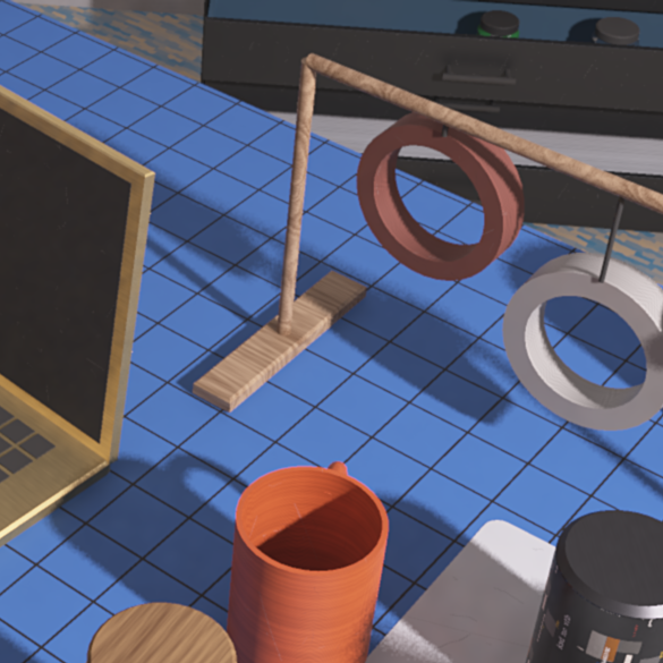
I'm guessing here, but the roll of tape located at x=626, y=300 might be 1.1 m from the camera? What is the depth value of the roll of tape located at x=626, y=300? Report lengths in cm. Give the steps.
Physical size ≈ 10.4 cm
Opposite edges: (531, 276), (661, 406)
Size in pixels = sqrt((661 - 531)^2 + (406 - 276)^2) = 184 px
Focal length ≈ 1670 px
Depth = focal length * physical size / size in pixels = 1670 * 10.4 / 184 = 94.4 cm
